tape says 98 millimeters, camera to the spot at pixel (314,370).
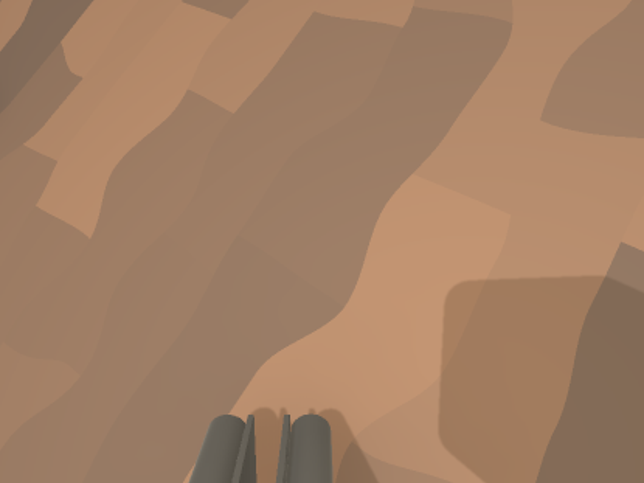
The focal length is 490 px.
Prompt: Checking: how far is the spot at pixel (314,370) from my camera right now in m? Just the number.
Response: 0.098

